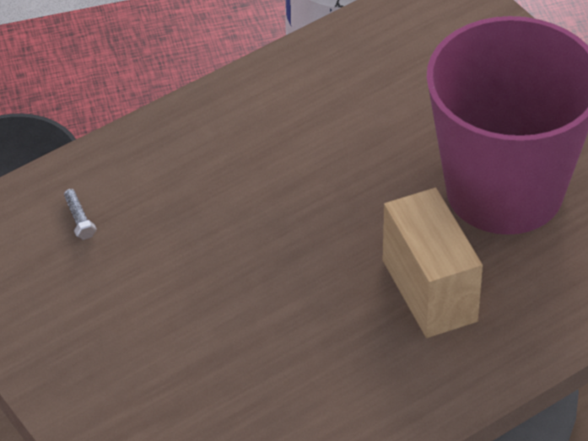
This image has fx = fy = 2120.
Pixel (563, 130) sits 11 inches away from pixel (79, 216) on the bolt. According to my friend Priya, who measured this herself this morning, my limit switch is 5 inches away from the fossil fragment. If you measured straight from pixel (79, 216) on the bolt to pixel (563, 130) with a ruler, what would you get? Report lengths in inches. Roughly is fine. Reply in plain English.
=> From pixel (79, 216) on the bolt to pixel (563, 130) it is 11 inches.
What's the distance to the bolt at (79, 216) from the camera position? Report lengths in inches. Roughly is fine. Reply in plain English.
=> Seen from the camera, the bolt at (79, 216) lies at a depth of 47 inches.
